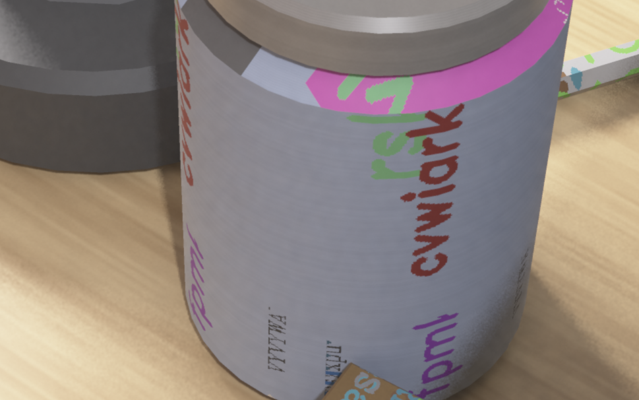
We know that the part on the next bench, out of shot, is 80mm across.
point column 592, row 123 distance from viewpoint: 541mm.
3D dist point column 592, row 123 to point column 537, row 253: 46mm.
